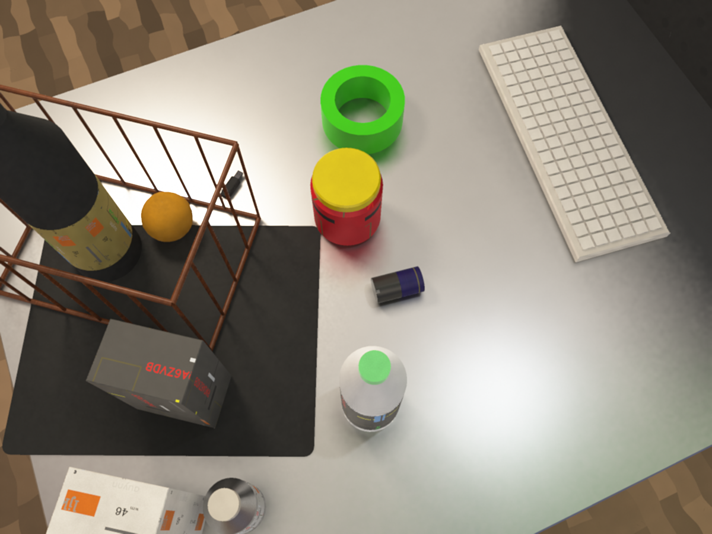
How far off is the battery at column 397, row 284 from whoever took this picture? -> 794 mm.
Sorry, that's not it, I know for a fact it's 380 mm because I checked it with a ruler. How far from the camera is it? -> 380 mm.
